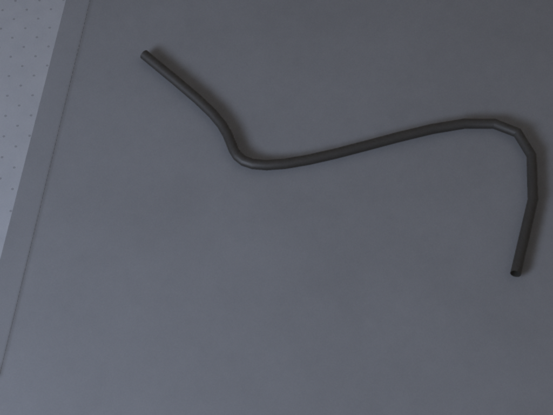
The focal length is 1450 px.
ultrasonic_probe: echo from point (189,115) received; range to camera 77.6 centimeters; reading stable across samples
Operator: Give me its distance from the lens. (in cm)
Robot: 77.6 centimeters.
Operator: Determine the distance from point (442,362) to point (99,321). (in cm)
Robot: ~16.8 centimeters.
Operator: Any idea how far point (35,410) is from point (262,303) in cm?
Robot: ~12.2 centimeters.
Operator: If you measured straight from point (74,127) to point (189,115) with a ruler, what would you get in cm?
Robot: ~6.2 centimeters.
